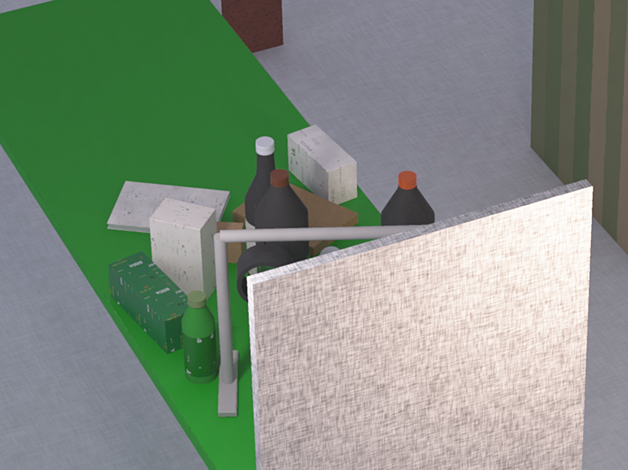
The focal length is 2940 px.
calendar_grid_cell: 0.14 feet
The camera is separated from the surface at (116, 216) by 17 feet.
